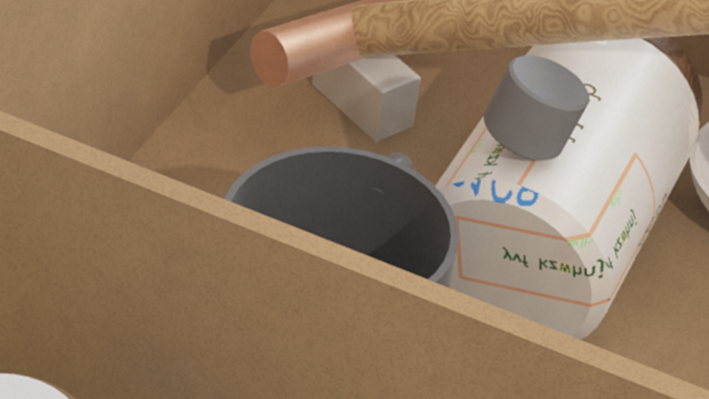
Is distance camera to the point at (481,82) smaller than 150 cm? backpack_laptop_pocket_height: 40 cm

Yes.

